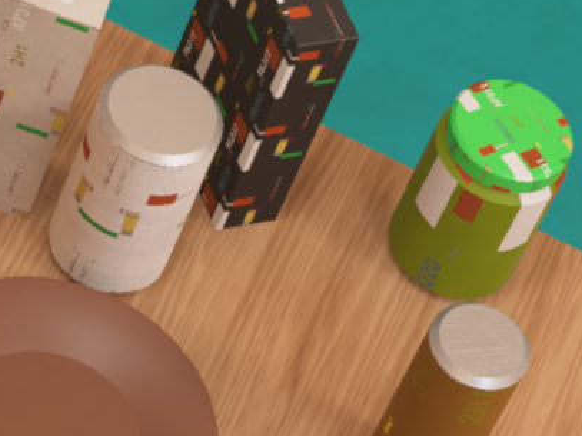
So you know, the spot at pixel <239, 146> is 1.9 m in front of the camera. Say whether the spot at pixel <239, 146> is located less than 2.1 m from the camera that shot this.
Yep
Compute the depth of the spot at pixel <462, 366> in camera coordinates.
It's 1.8 m away.
